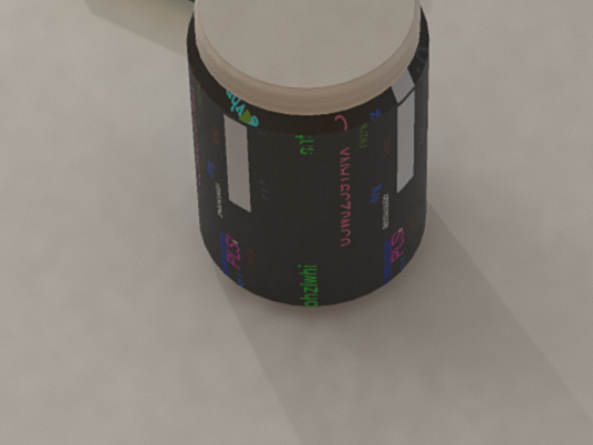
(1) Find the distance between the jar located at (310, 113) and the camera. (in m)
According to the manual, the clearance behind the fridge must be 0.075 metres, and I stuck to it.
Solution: 1.188 metres
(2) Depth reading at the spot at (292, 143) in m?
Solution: 1.197 metres
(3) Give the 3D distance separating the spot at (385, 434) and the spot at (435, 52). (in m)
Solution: 0.187 metres
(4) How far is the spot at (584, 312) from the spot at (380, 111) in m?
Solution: 0.138 metres
